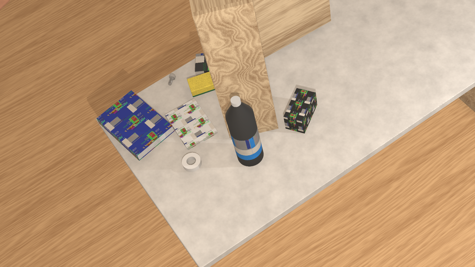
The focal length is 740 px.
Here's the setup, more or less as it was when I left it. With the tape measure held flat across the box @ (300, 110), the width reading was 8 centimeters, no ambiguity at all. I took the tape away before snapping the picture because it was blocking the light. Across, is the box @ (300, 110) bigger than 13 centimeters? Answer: nope
